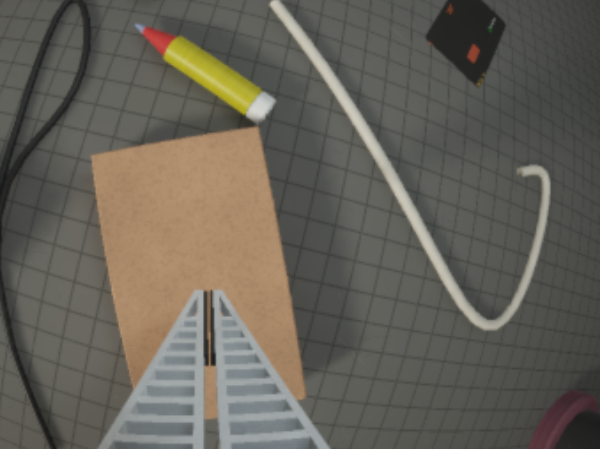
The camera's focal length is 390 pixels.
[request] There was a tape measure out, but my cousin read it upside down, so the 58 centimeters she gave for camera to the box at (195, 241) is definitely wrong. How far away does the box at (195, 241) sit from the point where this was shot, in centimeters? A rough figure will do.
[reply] 17
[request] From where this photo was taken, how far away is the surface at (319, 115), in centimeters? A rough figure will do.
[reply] 22
